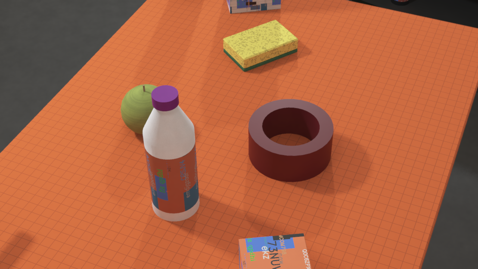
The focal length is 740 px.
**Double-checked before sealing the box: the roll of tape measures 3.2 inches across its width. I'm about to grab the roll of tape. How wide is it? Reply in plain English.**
Measured across, the roll of tape comes to 3.2 inches.

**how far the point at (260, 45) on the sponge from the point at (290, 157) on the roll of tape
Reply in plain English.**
The vector from the point at (260, 45) on the sponge to the point at (290, 157) on the roll of tape has a length of 8 inches.

